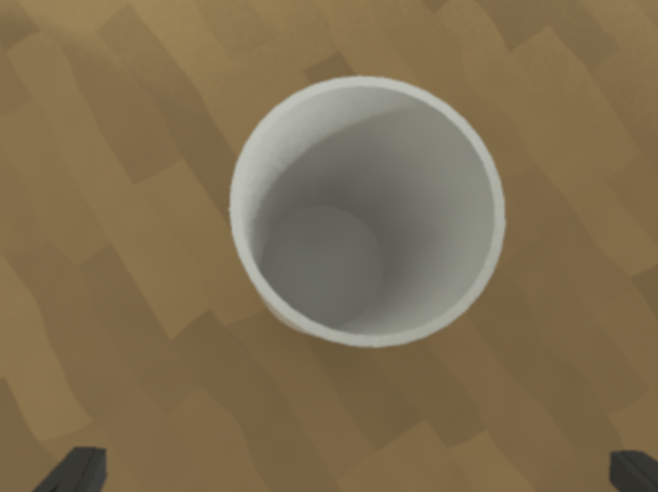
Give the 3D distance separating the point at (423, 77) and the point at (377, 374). 12.9 cm or so.
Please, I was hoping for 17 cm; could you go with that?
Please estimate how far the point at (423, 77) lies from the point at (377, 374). Around 12.9 cm.
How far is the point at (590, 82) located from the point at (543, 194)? 5.7 cm
